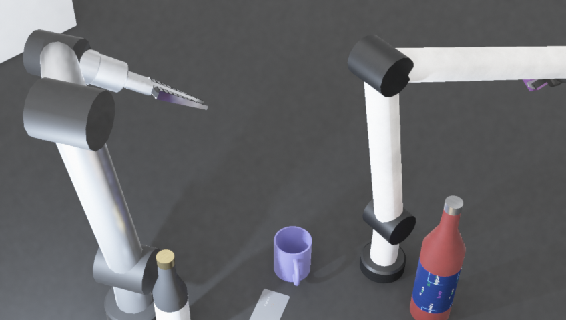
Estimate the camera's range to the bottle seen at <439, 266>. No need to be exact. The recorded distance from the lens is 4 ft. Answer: 4 ft
